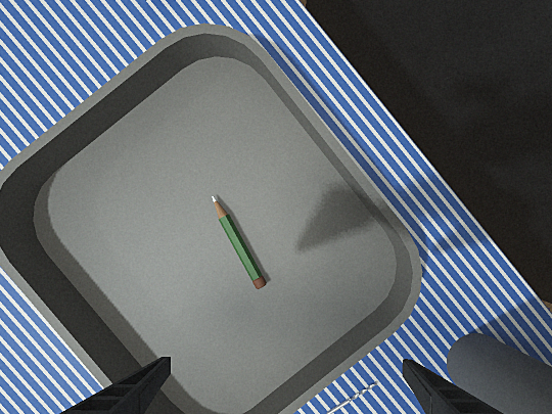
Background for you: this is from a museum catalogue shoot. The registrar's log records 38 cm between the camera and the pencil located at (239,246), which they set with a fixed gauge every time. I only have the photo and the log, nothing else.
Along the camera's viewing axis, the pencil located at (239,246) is 38 cm out.
